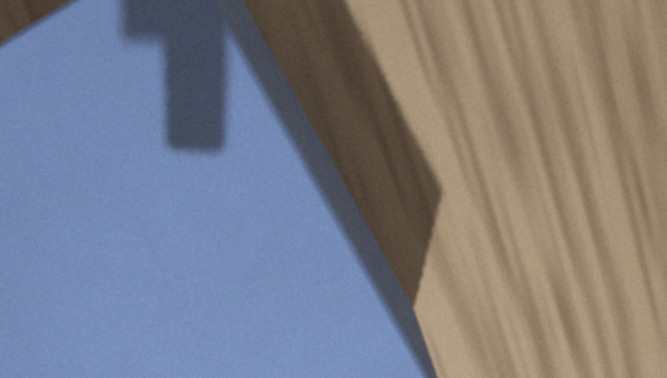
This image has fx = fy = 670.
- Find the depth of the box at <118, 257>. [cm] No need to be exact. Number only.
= 13
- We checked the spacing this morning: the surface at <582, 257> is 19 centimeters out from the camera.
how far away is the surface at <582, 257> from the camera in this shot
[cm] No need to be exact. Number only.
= 19
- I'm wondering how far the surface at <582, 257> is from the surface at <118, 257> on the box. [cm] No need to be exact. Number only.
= 13
